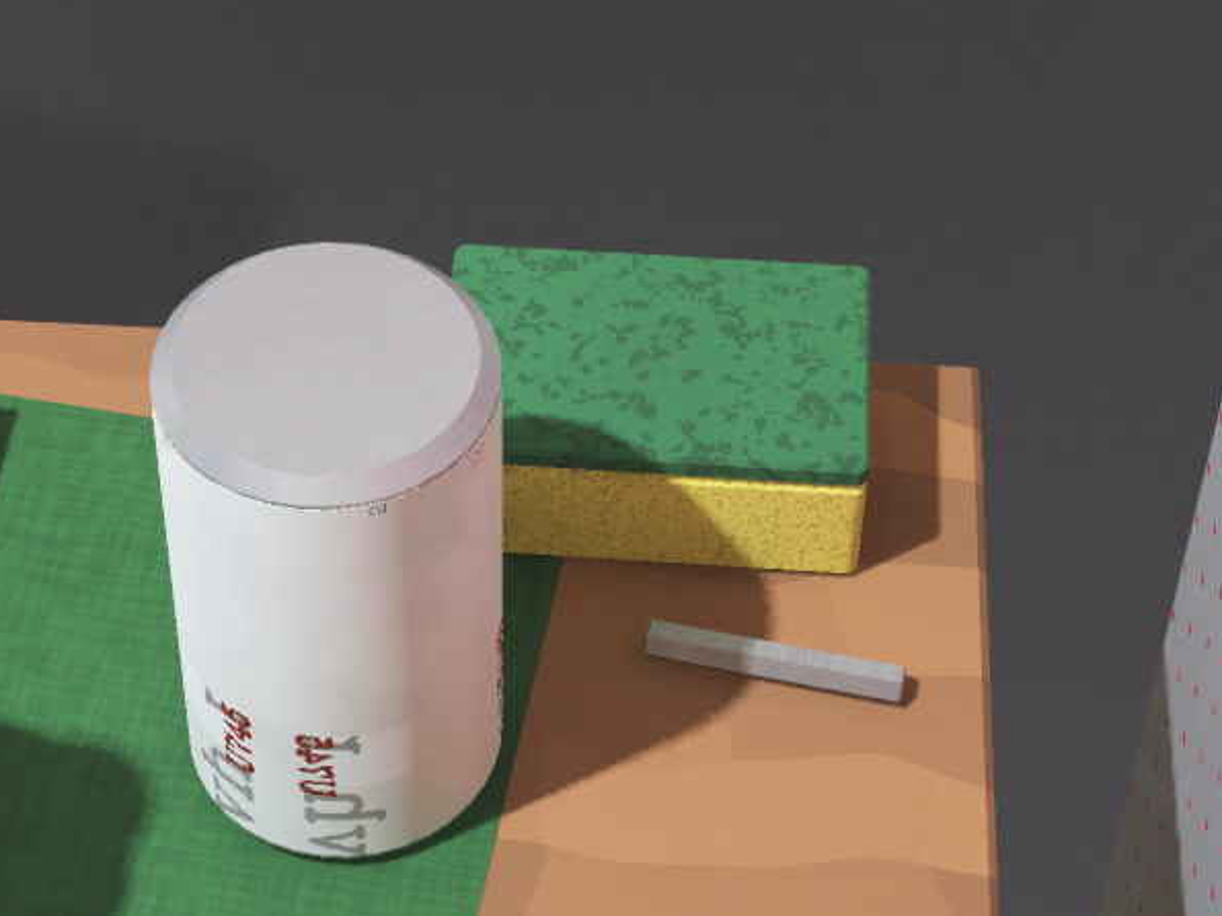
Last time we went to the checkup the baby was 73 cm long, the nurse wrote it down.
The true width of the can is 6.4 cm.
